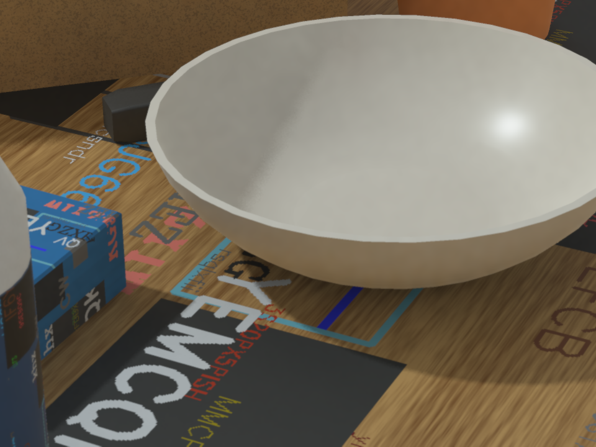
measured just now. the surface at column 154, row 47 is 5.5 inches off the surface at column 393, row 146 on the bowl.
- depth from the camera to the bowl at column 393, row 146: 33 inches
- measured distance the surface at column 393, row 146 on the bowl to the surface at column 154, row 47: 5.5 inches
